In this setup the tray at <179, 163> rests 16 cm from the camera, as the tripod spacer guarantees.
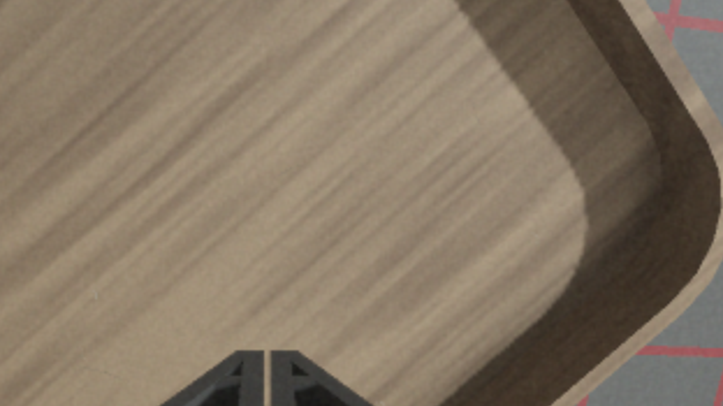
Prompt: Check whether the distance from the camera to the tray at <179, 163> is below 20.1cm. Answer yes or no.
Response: Yes.

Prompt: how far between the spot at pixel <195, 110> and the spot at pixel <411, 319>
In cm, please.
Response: 6.1cm.

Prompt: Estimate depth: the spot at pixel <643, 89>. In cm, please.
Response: 17.7cm.

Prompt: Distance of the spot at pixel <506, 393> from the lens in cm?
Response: 18.6cm.

